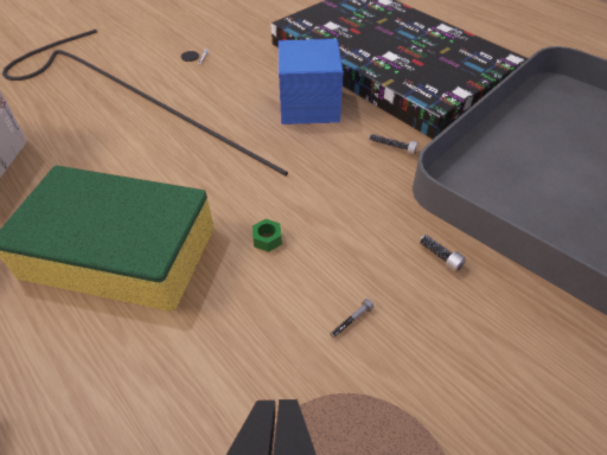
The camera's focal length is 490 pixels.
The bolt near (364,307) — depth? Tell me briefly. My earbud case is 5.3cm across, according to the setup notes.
30cm or so.
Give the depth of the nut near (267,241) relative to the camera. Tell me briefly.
32.9cm.
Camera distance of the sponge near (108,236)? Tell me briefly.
29.7cm.
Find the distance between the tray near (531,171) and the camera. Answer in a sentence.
It's 38.2cm away.
